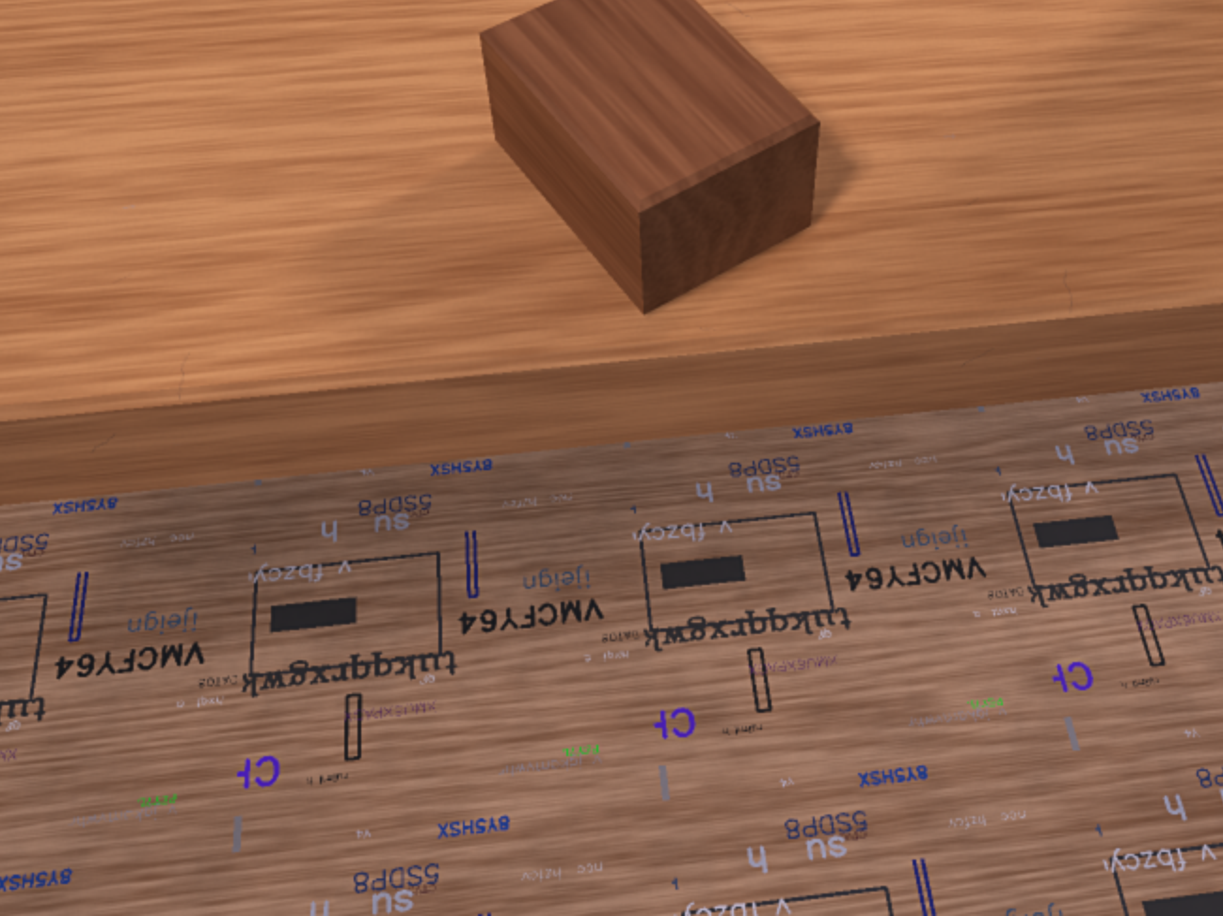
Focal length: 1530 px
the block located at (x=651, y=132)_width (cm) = 5.9
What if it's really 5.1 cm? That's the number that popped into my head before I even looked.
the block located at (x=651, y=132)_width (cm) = 5.9
